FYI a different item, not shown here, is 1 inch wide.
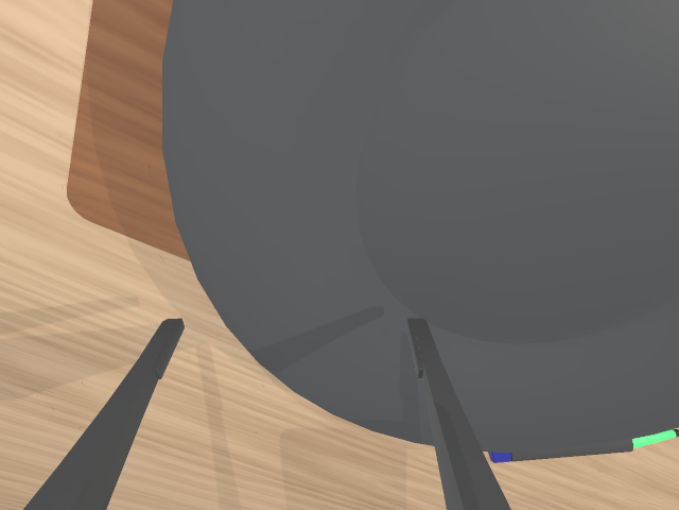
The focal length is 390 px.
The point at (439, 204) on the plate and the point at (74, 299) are 6 inches apart.
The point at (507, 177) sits 5 inches from the camera.
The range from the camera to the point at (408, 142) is 4 inches.
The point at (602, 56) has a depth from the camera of 4 inches.
